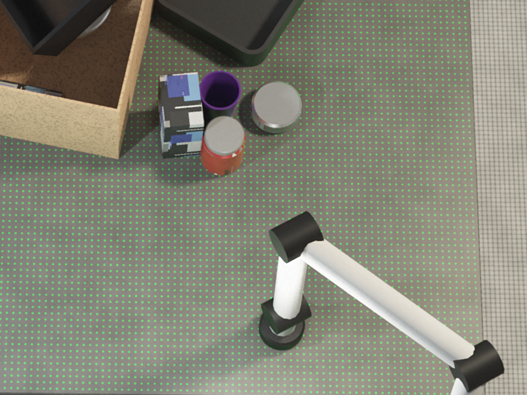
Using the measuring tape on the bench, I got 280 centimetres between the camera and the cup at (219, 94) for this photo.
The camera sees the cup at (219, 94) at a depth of 280 centimetres.
